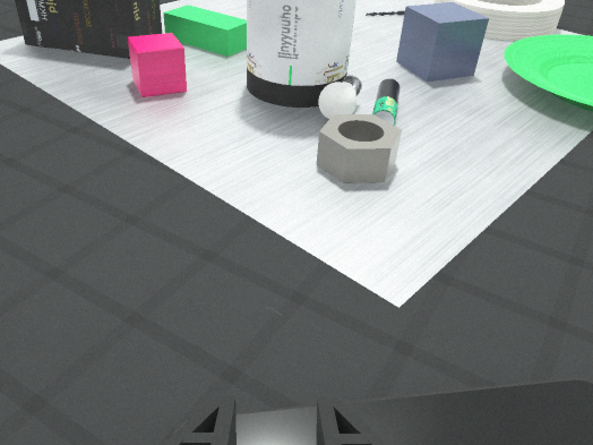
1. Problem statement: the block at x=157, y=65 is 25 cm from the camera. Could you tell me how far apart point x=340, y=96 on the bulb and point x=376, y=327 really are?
~11.9 cm
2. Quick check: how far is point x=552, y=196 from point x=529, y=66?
~11.4 cm
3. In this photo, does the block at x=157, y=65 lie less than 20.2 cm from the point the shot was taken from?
nope
